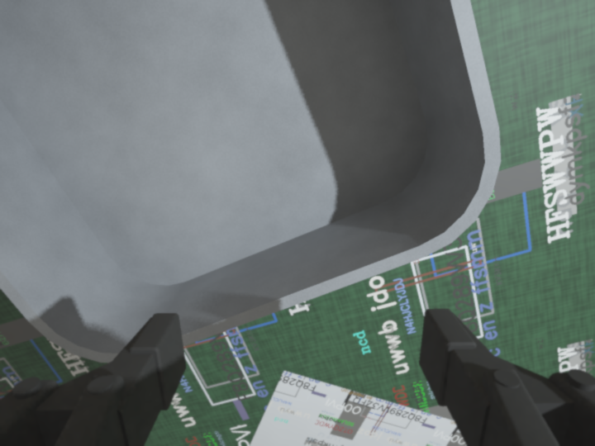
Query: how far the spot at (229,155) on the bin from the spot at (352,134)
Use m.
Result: Approx. 0.072 metres.
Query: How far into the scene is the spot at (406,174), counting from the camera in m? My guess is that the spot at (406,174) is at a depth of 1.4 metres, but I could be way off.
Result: Approx. 0.206 metres.
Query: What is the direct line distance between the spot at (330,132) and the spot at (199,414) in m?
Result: Approx. 0.242 metres.
